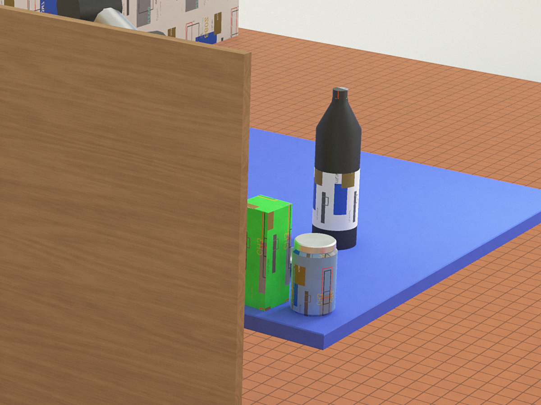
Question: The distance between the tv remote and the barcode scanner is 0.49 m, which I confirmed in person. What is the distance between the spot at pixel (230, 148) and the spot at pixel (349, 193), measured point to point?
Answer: 0.76 m

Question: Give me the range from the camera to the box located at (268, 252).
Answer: 3.39 m

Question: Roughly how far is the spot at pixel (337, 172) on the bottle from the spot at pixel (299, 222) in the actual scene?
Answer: 0.23 m

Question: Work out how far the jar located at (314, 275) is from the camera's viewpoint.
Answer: 3.37 m

